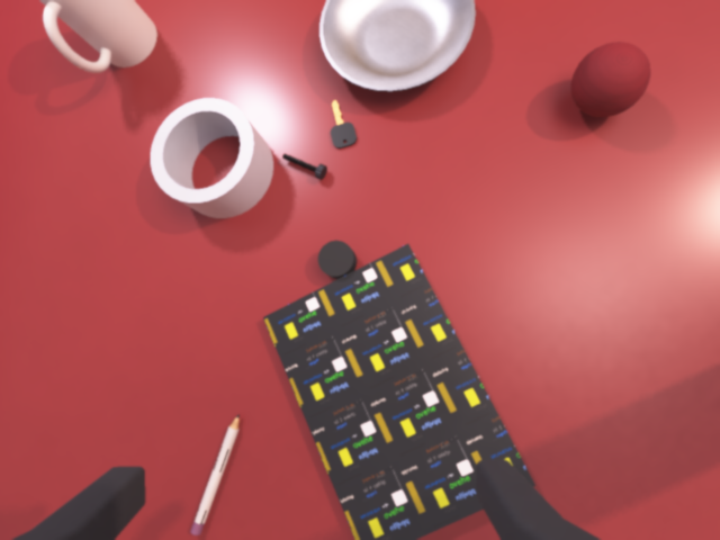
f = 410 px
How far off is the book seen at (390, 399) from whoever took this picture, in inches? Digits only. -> 13.6
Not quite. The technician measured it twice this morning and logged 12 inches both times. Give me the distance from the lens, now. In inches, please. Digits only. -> 12
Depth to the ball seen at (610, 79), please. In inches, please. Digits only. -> 11.2
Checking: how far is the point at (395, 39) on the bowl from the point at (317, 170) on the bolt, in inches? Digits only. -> 5.4
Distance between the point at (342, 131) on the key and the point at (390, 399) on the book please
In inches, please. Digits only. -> 8.9
